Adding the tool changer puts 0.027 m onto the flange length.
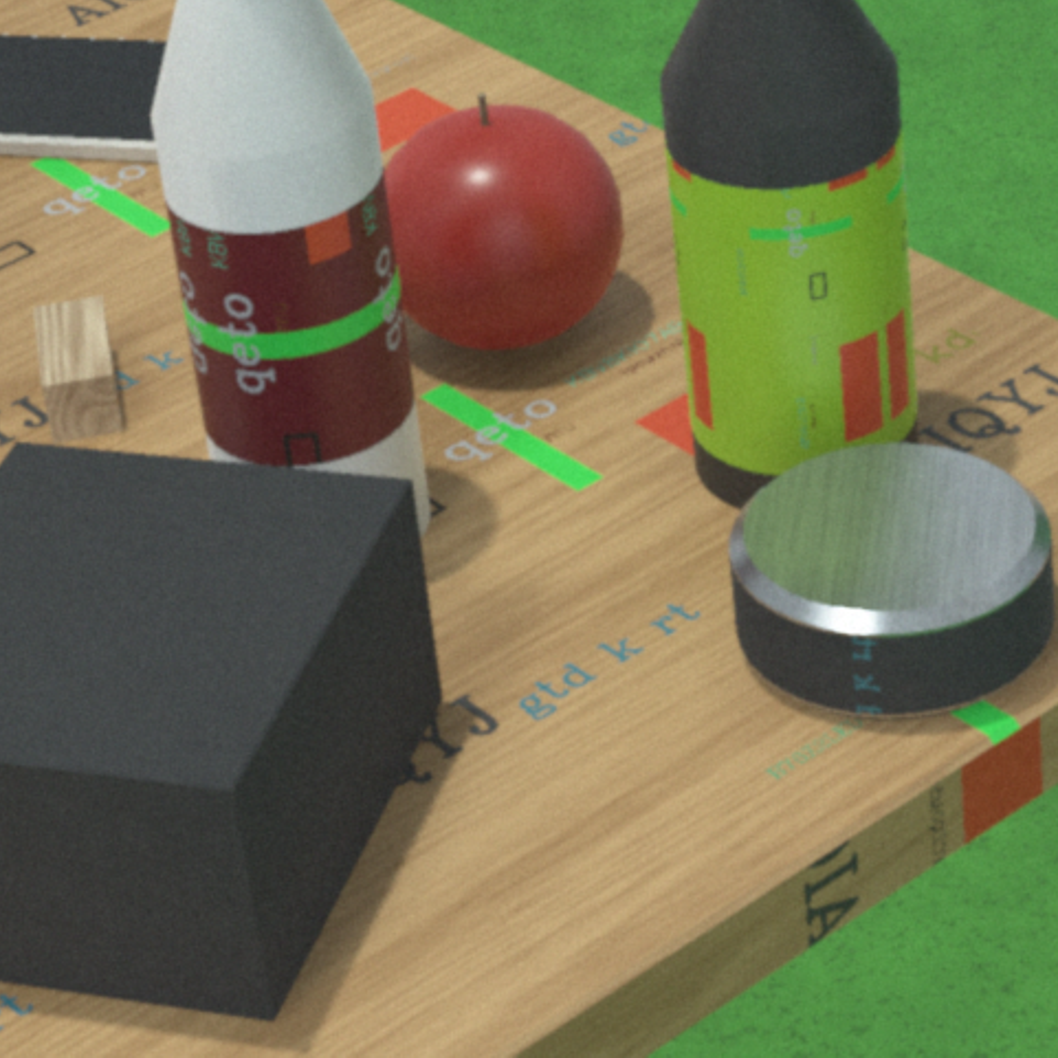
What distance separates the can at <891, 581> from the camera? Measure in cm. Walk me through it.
Actual span ≈ 8.3 cm
Edge pixels: (734, 593), (1052, 570)
Apparent span = √((1052 - 734)² + (593 - 570)²) = 319 px
Focal length ≈ 3720 px
Depth = focal length × actual span / apparent span = 3720 × 8.3 / 319 = 96.8 cm
